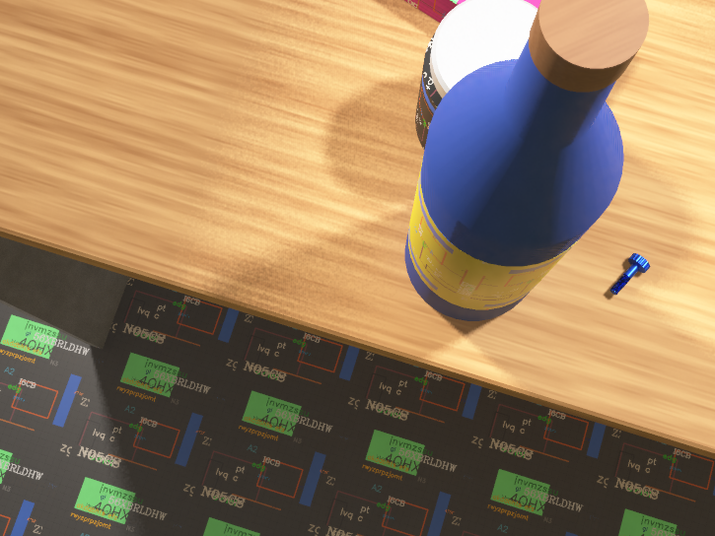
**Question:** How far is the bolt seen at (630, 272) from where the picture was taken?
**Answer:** Approx. 553mm.

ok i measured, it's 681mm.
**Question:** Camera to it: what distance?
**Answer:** 681mm.

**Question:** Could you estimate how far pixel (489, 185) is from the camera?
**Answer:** Approx. 435mm.

